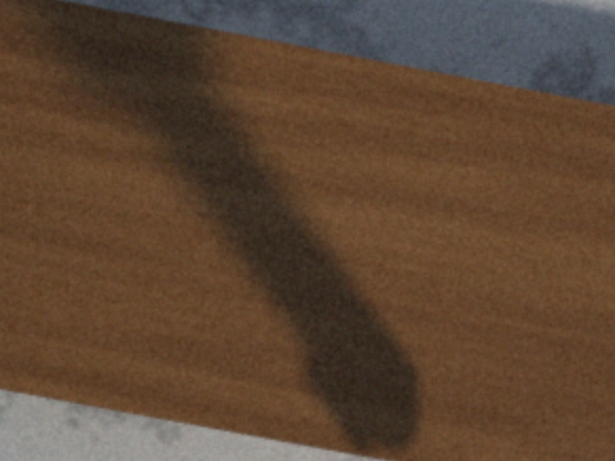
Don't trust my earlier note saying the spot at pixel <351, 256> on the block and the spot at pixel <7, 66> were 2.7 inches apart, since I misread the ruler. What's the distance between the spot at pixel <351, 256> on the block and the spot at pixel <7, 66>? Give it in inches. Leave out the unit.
2.3

